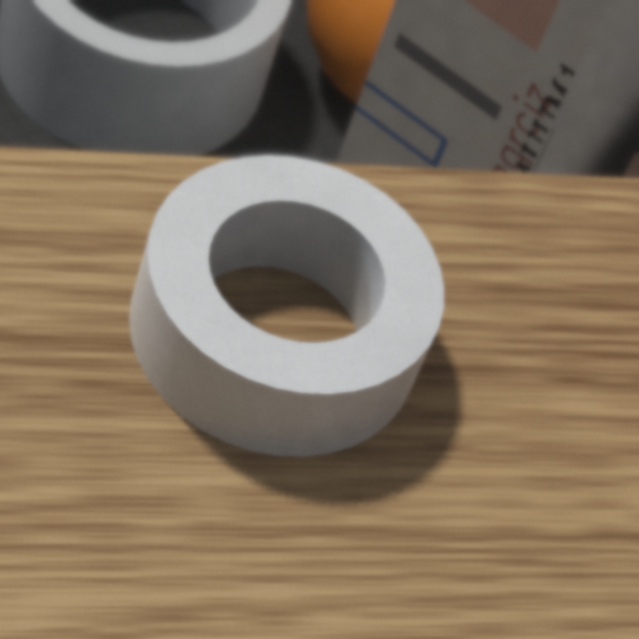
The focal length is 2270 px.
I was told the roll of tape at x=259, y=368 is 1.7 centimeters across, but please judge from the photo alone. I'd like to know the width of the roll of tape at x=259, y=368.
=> ~5.2 centimeters
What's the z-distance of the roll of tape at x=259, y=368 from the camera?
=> ~38.3 centimeters
